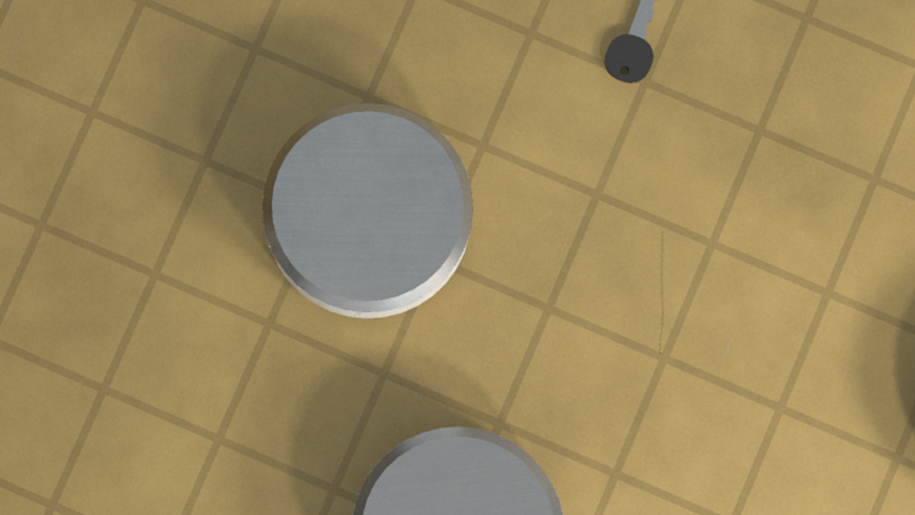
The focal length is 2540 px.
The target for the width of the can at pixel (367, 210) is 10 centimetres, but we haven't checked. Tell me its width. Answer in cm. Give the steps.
Distance from the camera: about 102.2 cm
Endpoints: (263, 211), (472, 211)
Span in the image = 472 - 263 = 209 px
Physical span = distance from the camera * span in the image / focal length = 102.2 * 209 / 2540 = 8.4 cm
